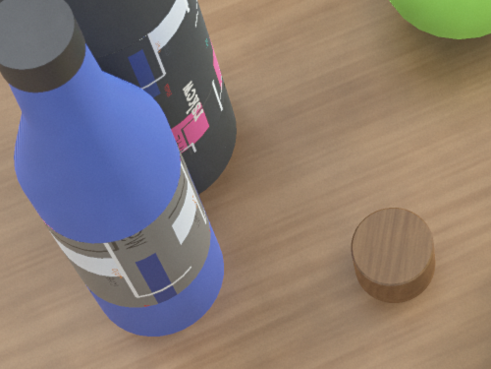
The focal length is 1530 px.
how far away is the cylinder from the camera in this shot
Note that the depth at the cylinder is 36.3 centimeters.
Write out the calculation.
Depth = 36.3 cm (your figure)
No estimate is needed, so the answer is 36.3 cm.
